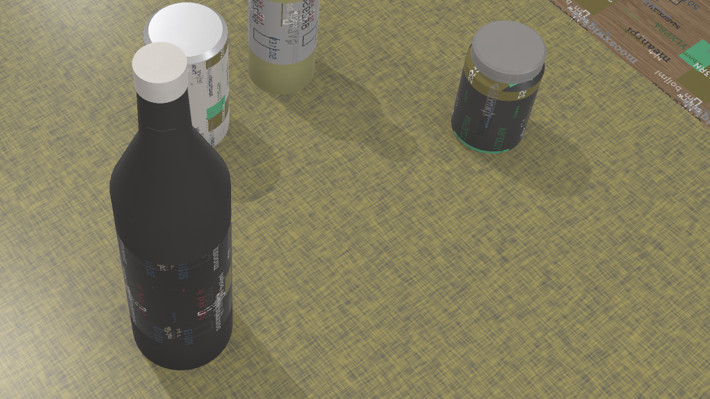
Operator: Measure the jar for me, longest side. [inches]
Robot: Around 4.5 inches, longest side.
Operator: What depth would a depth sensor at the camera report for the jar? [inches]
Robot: Depth: 34.4 inches.
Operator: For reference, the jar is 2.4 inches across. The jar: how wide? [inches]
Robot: I'll go with the given 2.4 inches.
